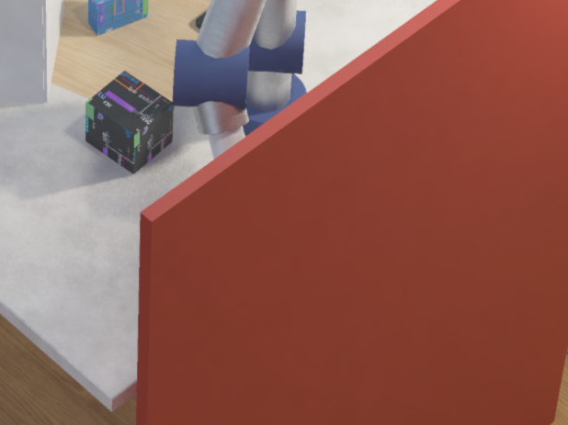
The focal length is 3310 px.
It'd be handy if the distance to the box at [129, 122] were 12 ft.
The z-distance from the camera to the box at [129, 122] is 14.6 ft.
